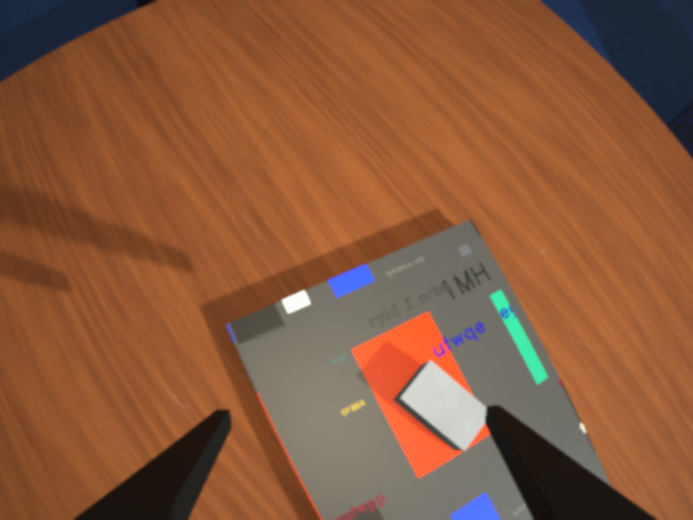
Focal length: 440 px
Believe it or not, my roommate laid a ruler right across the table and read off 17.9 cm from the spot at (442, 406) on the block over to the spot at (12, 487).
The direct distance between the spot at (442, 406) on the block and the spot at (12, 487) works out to 17.9 cm.
